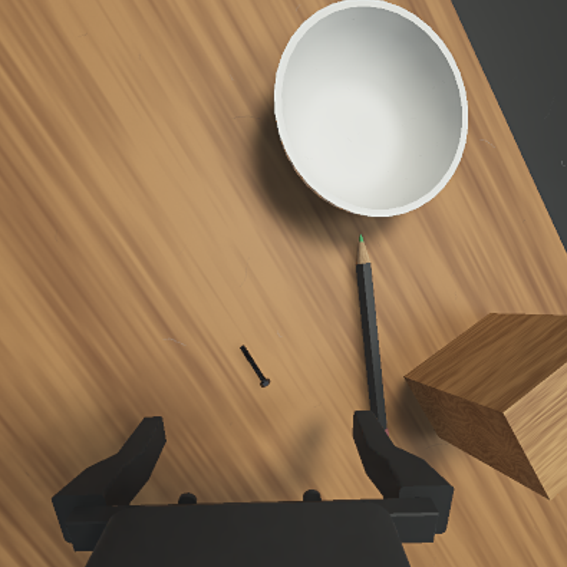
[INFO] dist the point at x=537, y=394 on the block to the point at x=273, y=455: 115 millimetres
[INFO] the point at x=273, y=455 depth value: 159 millimetres
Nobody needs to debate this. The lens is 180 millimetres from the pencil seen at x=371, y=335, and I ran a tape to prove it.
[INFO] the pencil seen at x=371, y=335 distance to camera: 180 millimetres
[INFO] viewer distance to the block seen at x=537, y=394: 131 millimetres
